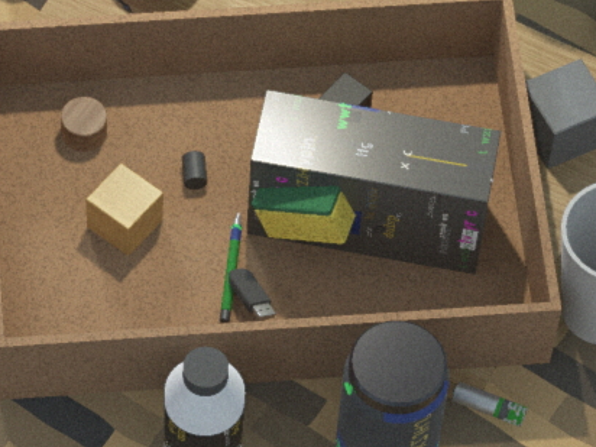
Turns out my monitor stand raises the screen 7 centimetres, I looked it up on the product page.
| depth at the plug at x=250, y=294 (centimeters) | 227 |
